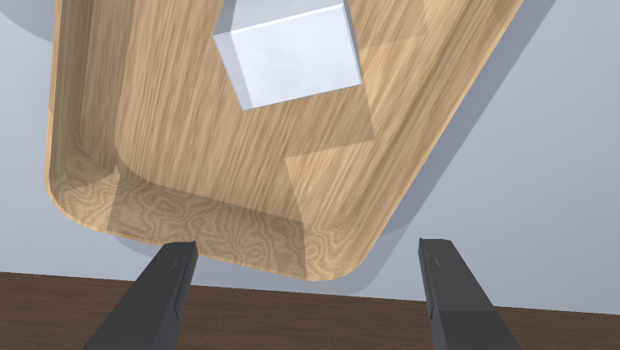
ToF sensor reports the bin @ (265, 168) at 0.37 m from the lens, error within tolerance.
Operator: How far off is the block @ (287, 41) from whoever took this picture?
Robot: Approx. 0.254 m
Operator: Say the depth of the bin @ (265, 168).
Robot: 0.37 m
